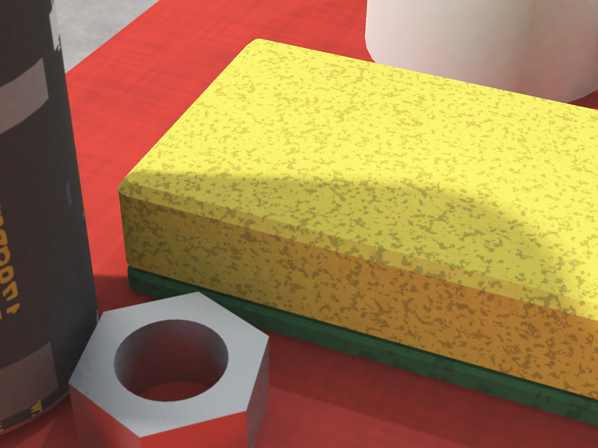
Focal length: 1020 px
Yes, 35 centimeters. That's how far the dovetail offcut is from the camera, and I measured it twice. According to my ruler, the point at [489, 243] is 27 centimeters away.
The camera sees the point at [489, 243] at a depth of 27 centimeters.
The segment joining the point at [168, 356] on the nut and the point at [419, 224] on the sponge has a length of 8 centimeters.
